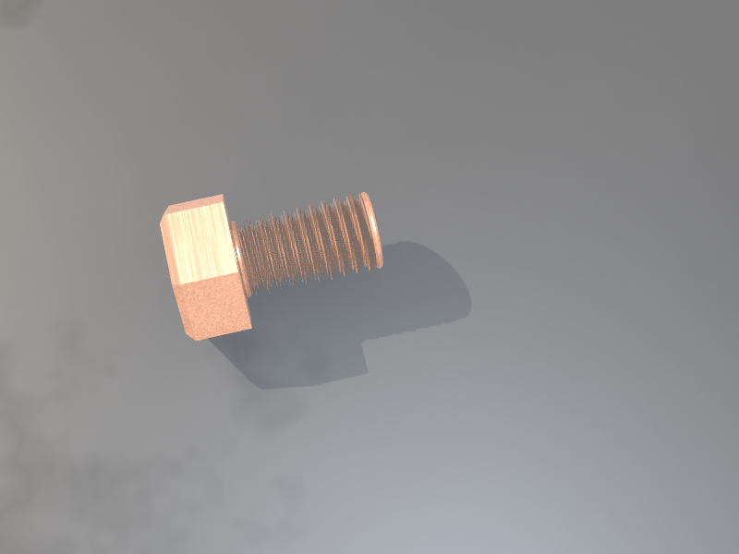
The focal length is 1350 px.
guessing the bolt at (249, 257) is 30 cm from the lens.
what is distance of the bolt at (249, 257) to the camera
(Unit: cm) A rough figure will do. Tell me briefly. 32 cm from the camera.
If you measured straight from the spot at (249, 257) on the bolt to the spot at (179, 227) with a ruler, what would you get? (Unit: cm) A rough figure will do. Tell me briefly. Looks like 2 cm.
